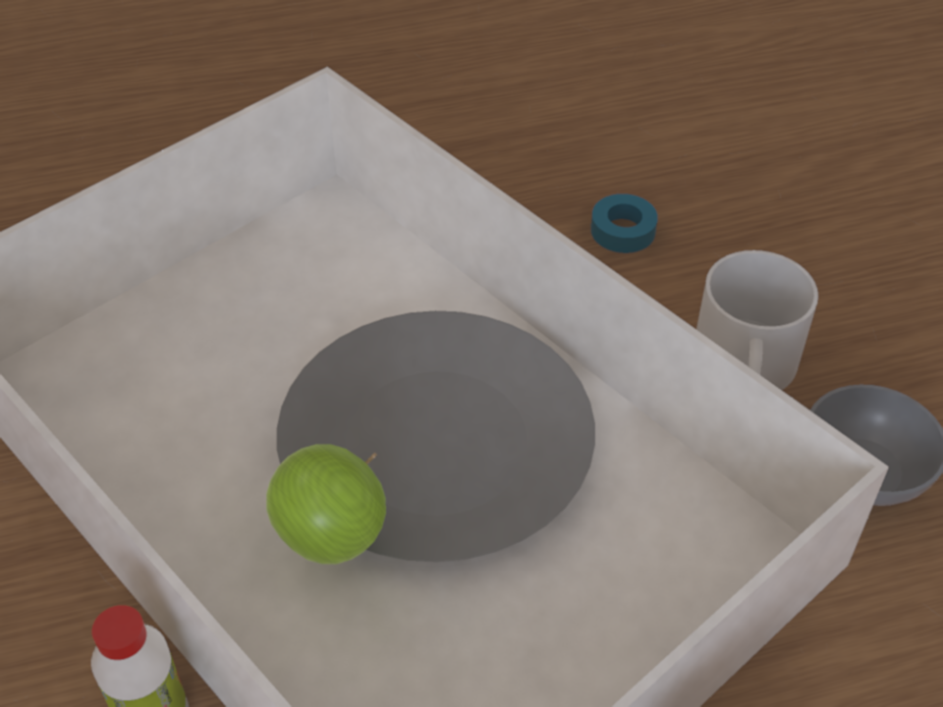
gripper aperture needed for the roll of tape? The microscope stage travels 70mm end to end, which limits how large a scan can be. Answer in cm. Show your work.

Depth ~ 113.8 cm
Edge pixels: (591, 218), (655, 228)
Apparent span = sqrt((655 - 591)**2 + (228 - 218)**2) = 65 px
Focal length ~ 1260 px
Physical span = depth * apparent span / focal length = 113.8 * 65 / 1260 = 5.9 cm
